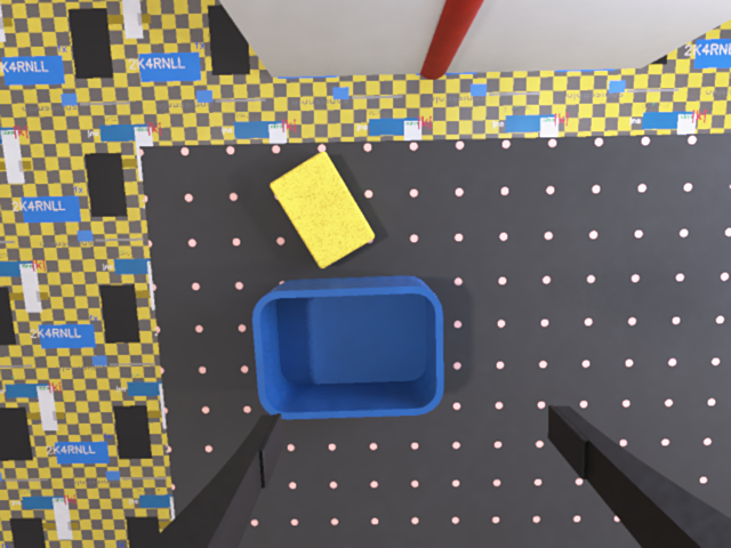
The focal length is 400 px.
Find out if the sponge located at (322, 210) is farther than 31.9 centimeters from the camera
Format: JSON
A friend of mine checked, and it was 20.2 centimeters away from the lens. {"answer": false}
